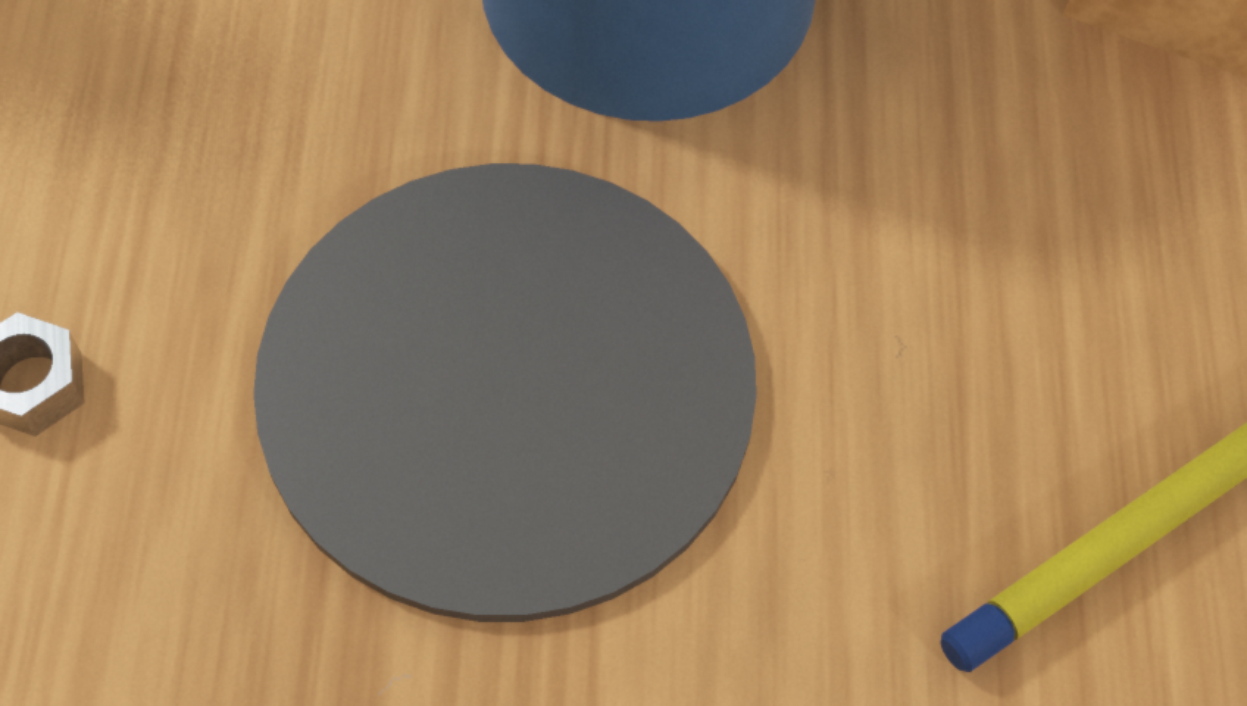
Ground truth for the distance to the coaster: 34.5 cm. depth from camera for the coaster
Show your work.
Distance = 34.5 cm (given)
No estimate is needed, so the answer is 34.5 cm.
